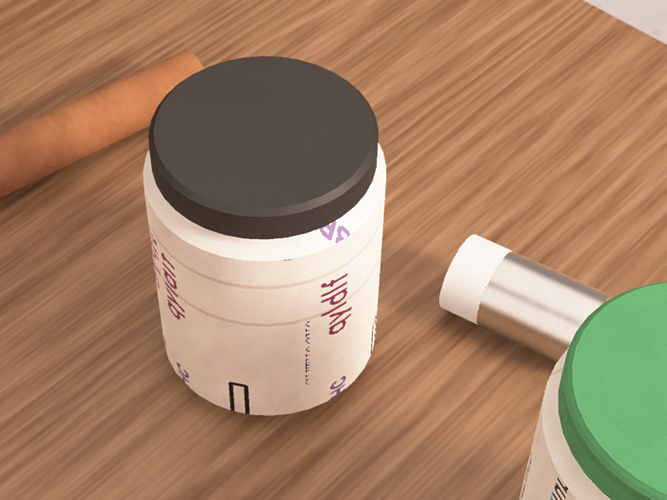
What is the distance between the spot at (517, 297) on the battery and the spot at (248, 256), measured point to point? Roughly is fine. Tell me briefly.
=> roughly 5 inches
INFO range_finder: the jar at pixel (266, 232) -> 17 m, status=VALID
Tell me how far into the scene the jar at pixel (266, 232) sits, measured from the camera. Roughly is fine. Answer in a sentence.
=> Roughly 17 inches. The 17 m figure must have the wrong number or unit.
